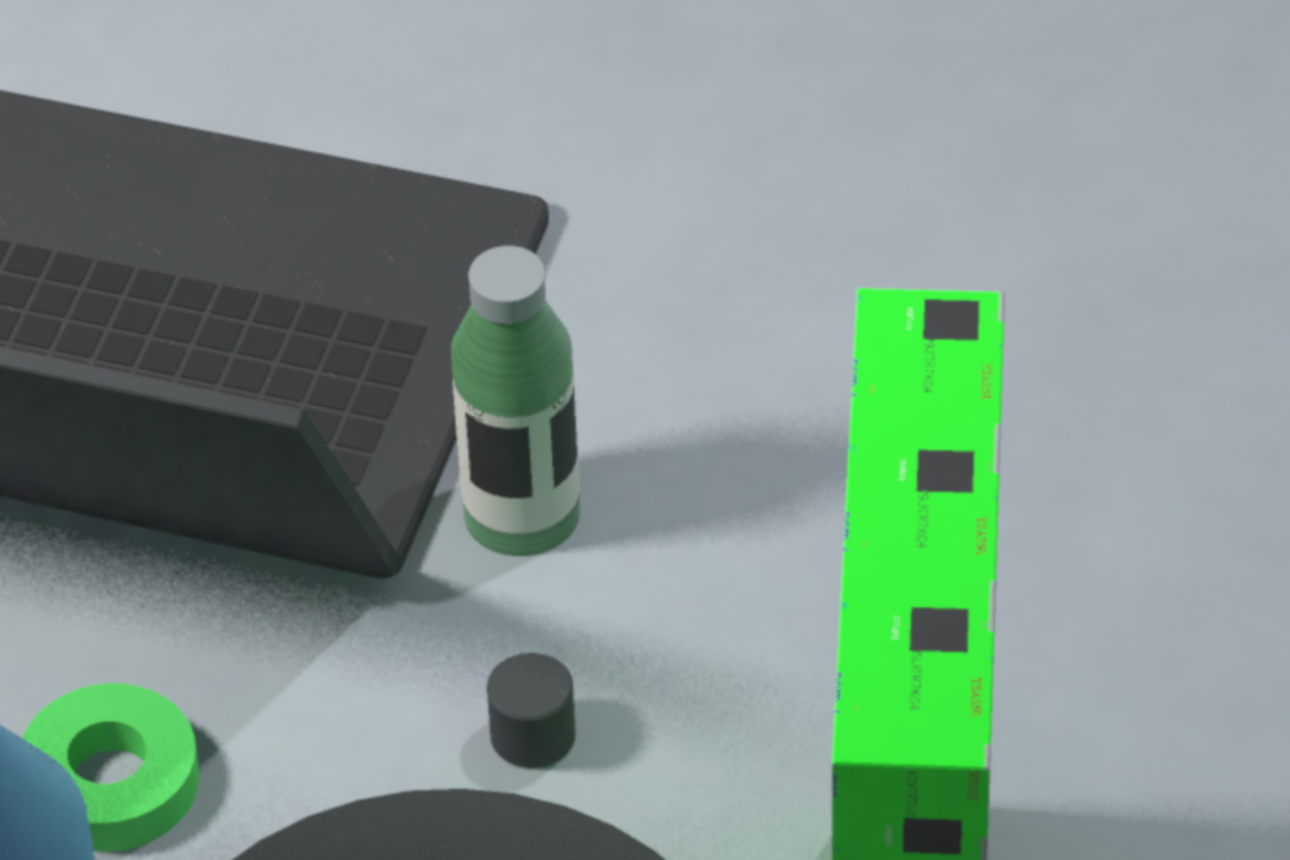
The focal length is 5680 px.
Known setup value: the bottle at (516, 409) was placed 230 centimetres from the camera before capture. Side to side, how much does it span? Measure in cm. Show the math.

Depth ~ 230.0 cm (from the question)
Edges: (454, 404), (574, 397)
Size in pixels = sqrt((574 - 454)**2 + (404 - 397)**2) = 120 px
Actual size = depth * size in pixels / focal length = 230.0 * 120 / 5680 = 4.9 cm
